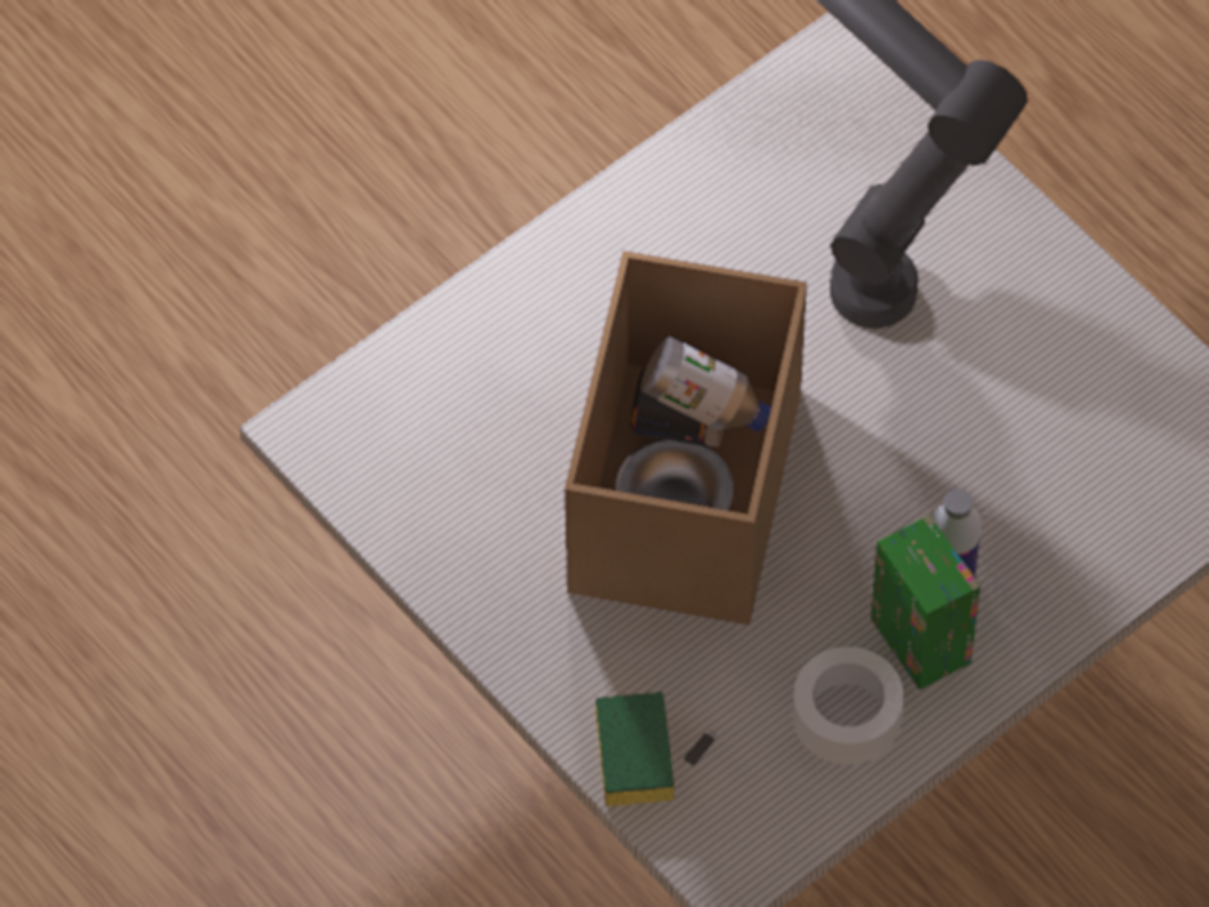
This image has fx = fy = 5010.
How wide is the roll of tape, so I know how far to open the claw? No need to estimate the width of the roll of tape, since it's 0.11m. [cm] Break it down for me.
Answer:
True size ~ 11.0 cm (given)
There's nothing to calculate: the width is 11.0 cm.
